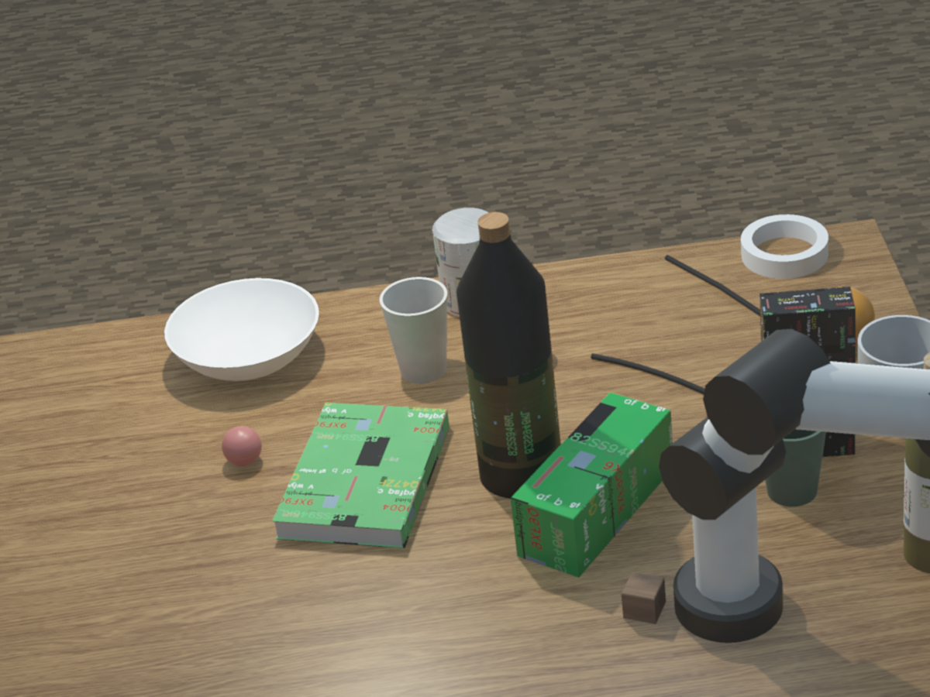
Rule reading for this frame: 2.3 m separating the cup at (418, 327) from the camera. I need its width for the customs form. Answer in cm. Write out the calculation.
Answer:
Distance = 230.0 cm (your figure)
Opposite edges: (388, 330), (446, 330)
Size in pixels = 446 - 388 = 58 px
Focal length ≈ 2140 px
Actual size = distance · size in pixels / focal length = 230.0 · 58 / 2140 = 6.2 cm
